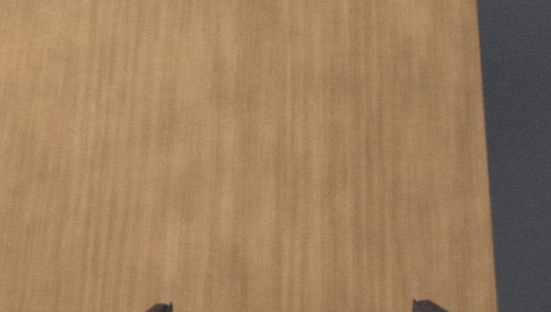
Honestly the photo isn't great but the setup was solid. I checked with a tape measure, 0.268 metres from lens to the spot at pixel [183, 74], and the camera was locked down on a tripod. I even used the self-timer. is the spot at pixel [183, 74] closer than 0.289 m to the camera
yes
